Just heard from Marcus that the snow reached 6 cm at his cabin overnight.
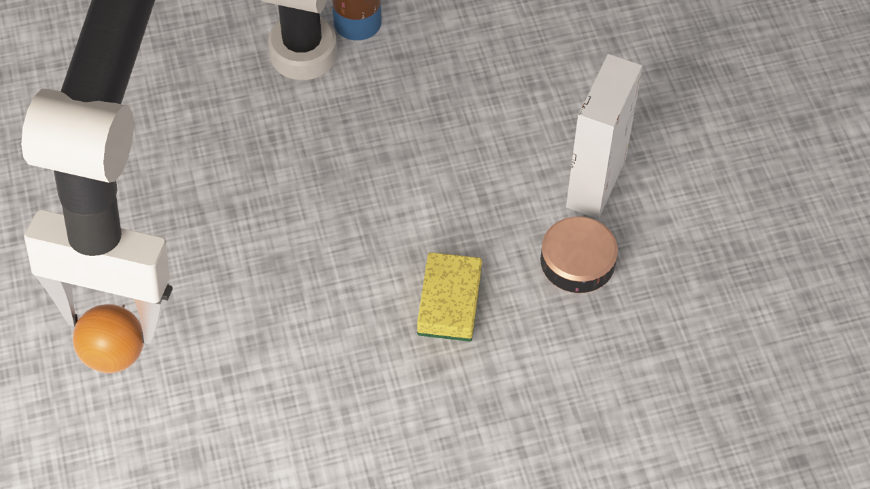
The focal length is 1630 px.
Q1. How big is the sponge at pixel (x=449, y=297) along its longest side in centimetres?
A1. Roughly 10 cm.

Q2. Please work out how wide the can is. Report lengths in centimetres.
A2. Roughly 8 cm.

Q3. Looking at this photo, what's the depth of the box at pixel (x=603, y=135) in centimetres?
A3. Roughly 175 cm.

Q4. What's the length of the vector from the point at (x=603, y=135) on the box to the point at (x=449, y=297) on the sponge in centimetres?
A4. Roughly 24 cm.

